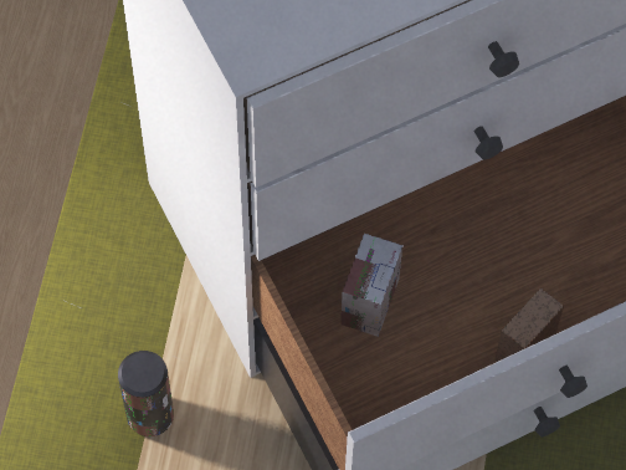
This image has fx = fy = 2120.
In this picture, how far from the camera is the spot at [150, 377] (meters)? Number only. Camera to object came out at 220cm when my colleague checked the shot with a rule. 2.2
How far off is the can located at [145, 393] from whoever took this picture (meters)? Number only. 2.19
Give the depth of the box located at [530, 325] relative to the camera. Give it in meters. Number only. 2.1
